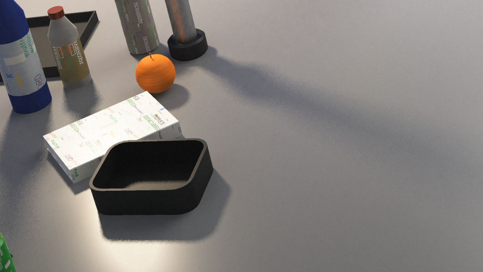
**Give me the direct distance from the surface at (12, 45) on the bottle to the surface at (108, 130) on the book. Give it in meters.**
Measured point to point, the surface at (12, 45) on the bottle and the surface at (108, 130) on the book are 0.26 m apart.

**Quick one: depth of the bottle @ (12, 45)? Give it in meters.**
The distance from the camera to the bottle @ (12, 45) is 2.11 m.

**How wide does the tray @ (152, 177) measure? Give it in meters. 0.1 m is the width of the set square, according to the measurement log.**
Edge to edge, the tray @ (152, 177) spans 0.19 m.

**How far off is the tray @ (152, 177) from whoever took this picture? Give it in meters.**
Seen from the camera, the tray @ (152, 177) lies at a depth of 1.9 m.

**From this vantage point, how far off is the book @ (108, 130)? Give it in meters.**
The depth at the book @ (108, 130) is 2.01 m.

